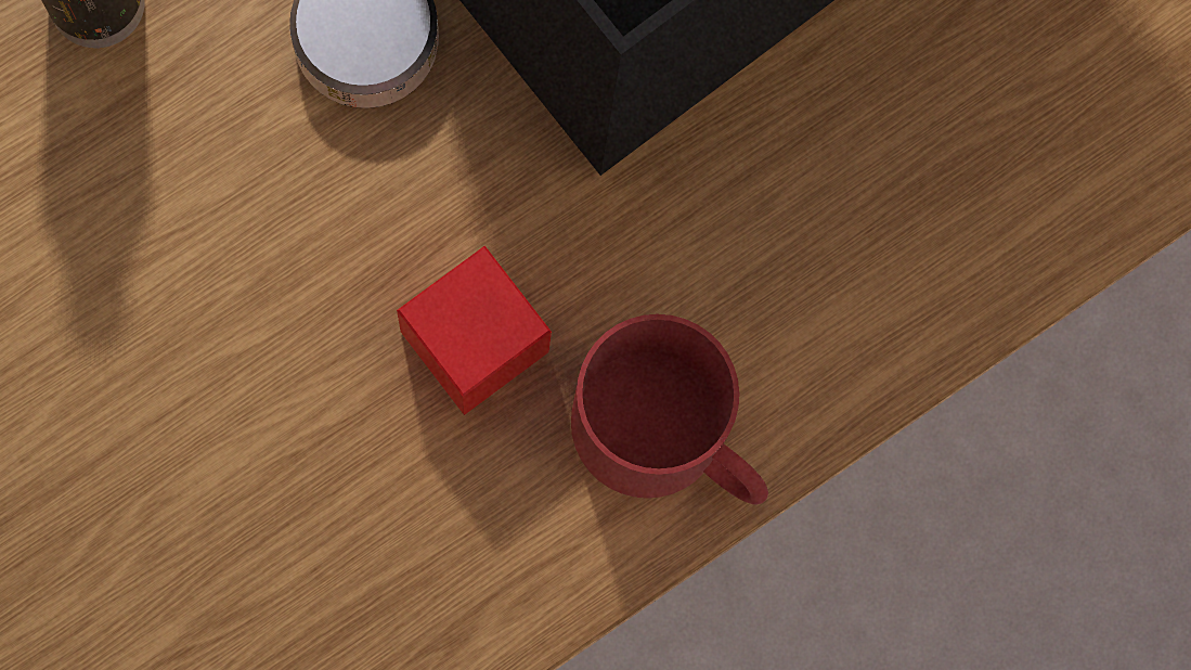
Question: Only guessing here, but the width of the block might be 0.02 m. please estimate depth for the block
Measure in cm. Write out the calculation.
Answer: True size ≈ 6.5 cm
Edges: (427, 365), (521, 294)
Size in the image = sqrt((521 - 427)^2 + (365 - 294)^2) = 118 px
Focal length ≈ 2380 px
Depth = focal length * true size / size in the image = 2380 * 6.5 / 118 = 131.1 cm
